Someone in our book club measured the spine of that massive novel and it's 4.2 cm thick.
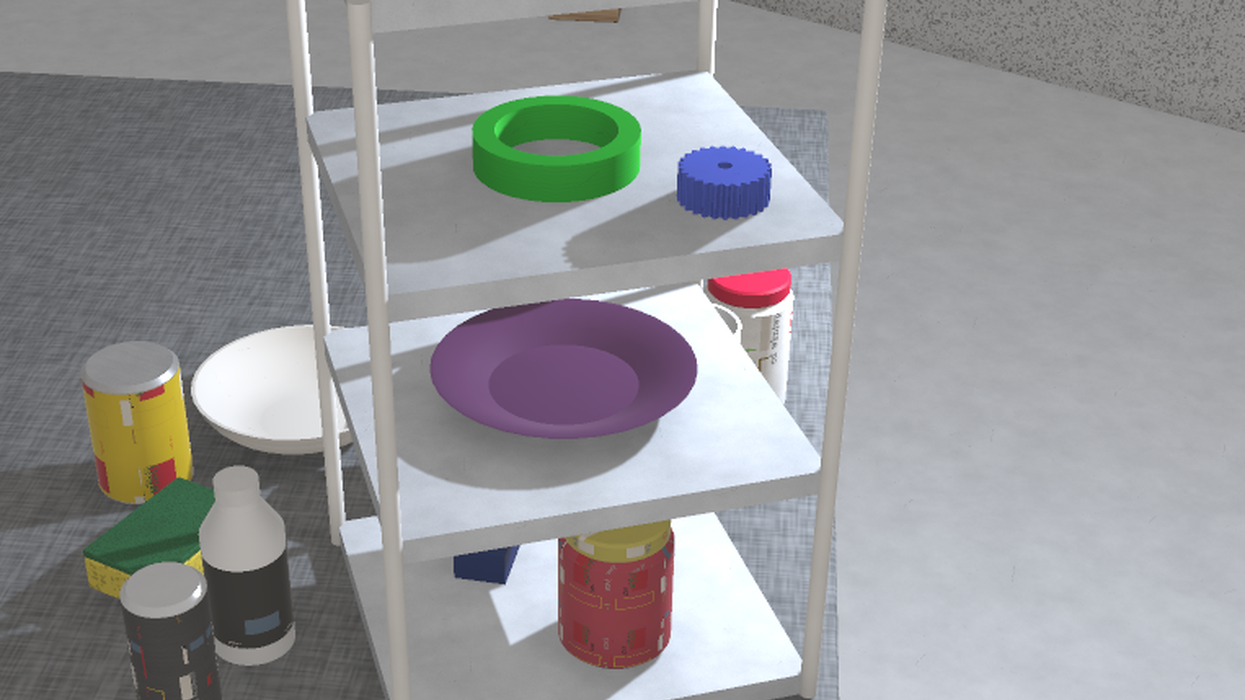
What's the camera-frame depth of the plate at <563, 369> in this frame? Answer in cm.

122.1 centimeters

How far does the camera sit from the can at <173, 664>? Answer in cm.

111.4 centimeters

